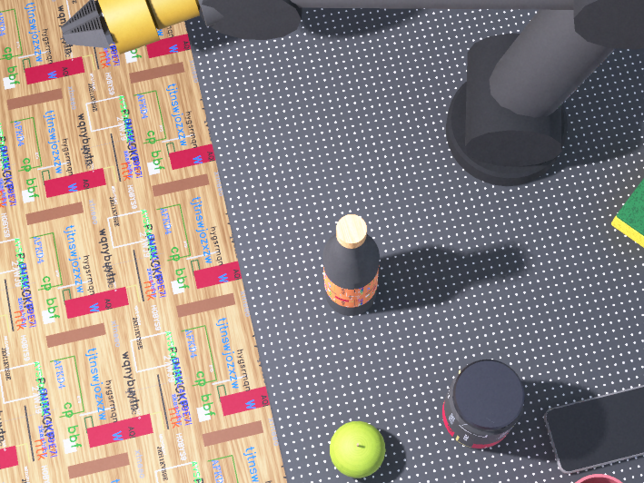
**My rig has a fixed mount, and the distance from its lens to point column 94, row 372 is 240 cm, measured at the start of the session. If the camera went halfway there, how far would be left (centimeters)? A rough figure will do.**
120

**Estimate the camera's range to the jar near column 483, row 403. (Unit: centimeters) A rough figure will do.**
145

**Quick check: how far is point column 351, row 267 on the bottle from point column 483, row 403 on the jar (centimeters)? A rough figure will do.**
22

